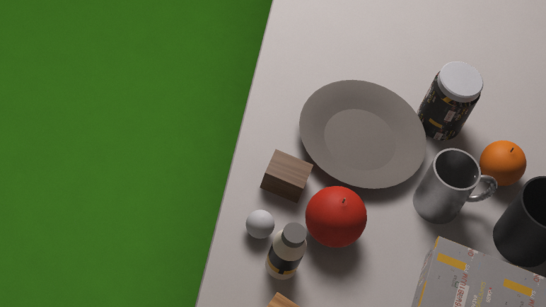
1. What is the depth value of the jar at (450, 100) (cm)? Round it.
155 centimetres.
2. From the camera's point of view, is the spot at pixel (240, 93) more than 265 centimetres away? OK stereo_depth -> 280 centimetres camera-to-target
Yes.
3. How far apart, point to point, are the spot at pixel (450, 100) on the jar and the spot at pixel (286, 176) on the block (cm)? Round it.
26 centimetres.
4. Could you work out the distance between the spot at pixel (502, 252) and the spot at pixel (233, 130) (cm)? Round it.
128 centimetres.
